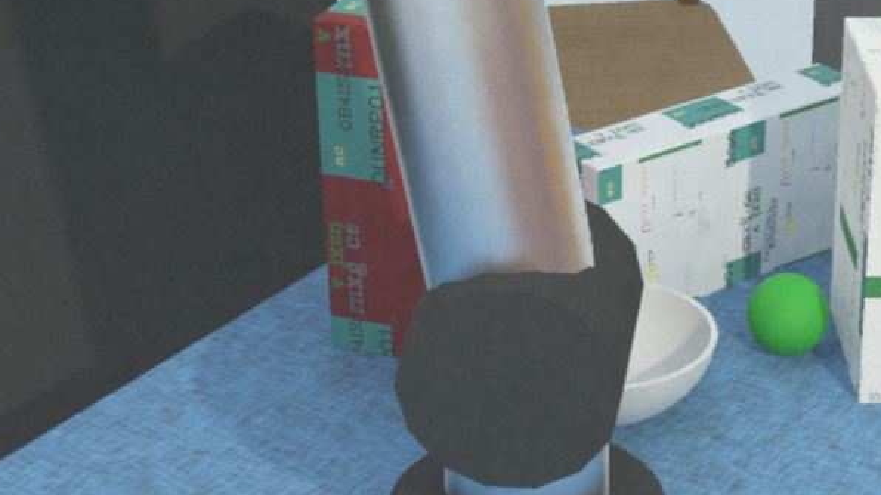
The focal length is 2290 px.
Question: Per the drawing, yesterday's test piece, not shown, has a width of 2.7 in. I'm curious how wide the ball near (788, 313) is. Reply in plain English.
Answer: The physical width of the ball near (788, 313) comes out to 1.5 in.

